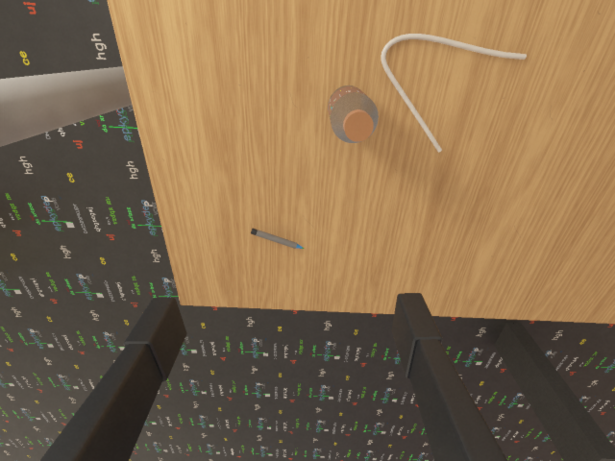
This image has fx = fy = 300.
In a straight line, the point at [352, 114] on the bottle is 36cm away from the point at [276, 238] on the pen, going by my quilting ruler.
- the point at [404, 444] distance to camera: 280cm
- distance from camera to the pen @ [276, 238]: 69.1cm
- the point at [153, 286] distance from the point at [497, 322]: 218.1cm
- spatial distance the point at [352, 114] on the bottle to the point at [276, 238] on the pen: 36cm
